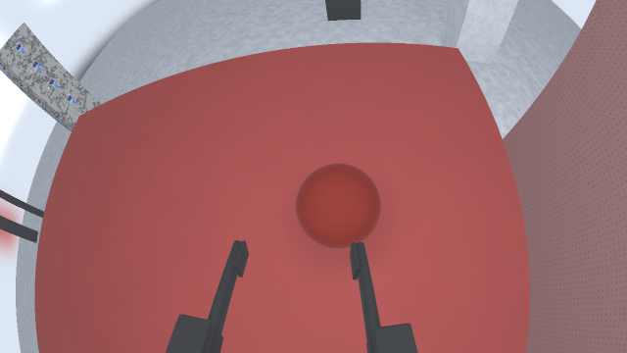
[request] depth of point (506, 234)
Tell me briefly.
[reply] 0.18 m.
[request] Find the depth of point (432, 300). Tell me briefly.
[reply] Maybe 0.172 m.
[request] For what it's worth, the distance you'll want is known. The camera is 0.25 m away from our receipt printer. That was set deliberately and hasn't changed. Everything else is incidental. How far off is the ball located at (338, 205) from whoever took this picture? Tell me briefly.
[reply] Depth: 0.152 m.
